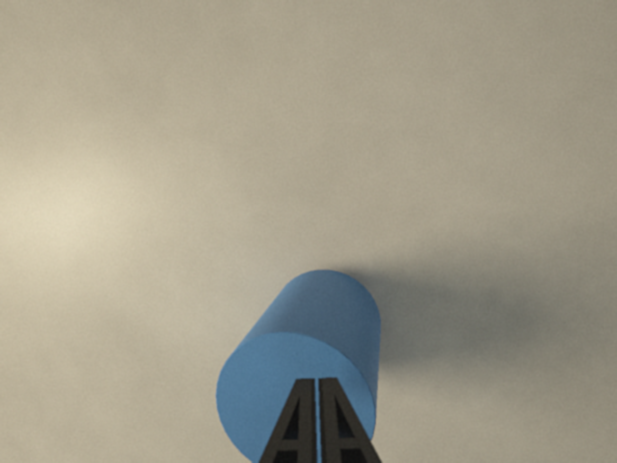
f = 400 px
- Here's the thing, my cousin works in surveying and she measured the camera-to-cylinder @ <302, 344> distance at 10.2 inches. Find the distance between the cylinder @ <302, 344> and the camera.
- It's 10.2 inches away.
